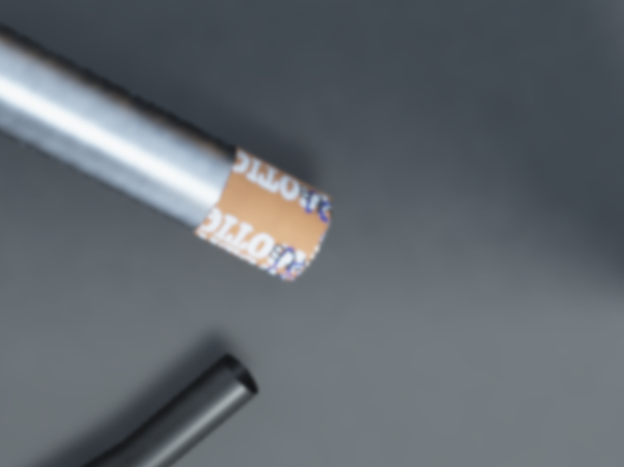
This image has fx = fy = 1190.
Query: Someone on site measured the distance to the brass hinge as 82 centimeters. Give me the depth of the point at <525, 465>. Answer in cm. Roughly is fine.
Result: 15 centimeters
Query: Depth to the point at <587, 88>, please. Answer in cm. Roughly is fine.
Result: 14 centimeters
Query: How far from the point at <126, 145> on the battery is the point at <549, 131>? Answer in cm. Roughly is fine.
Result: 5 centimeters
